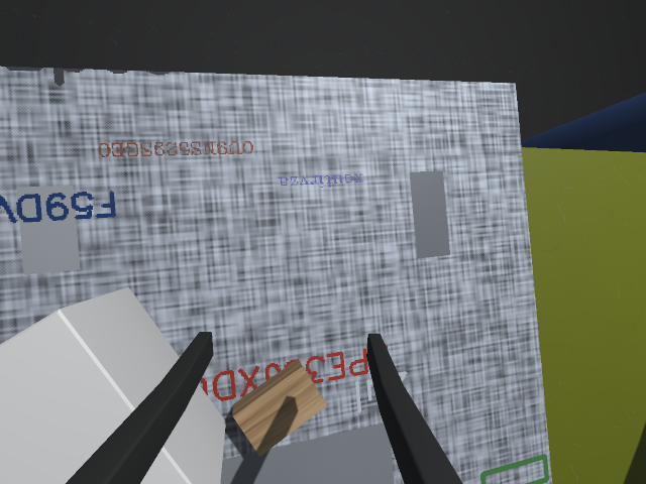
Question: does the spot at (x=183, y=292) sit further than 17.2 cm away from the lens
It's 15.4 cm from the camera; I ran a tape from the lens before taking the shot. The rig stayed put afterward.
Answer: nope

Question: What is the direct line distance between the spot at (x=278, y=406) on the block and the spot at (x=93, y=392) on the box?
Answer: about 7.9 cm

